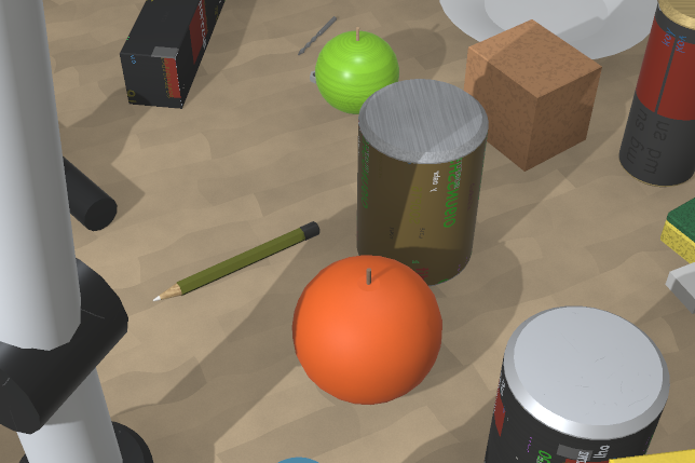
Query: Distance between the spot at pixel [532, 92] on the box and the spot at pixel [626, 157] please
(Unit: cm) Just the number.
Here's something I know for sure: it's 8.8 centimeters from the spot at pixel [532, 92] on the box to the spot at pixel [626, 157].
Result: 8.8
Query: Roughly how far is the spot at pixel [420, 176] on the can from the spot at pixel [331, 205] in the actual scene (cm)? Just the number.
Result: 13.3
